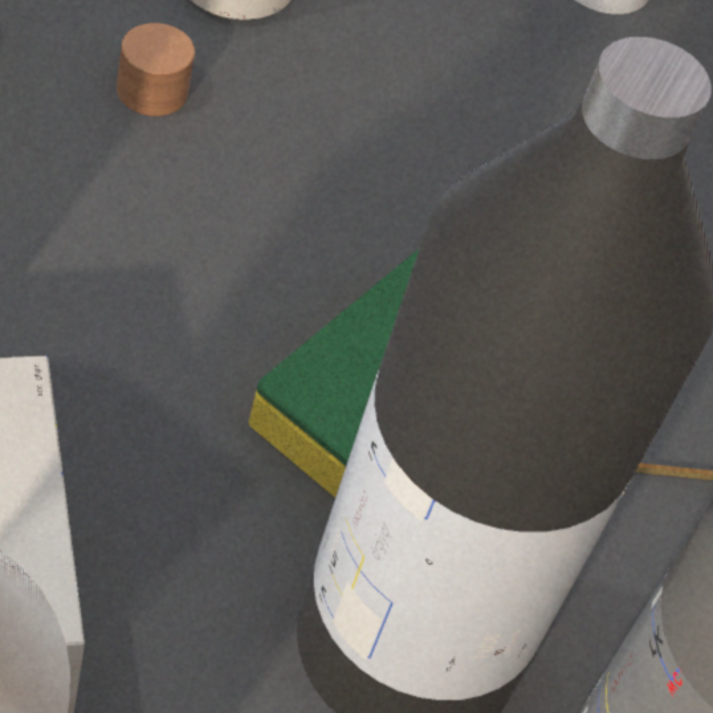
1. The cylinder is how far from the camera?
About 85.6 cm.
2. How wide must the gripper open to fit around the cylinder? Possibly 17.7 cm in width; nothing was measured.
About 3.3 cm.
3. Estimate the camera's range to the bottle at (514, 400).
About 51.5 cm.
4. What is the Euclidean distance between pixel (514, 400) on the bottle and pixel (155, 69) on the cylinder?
About 37.8 cm.
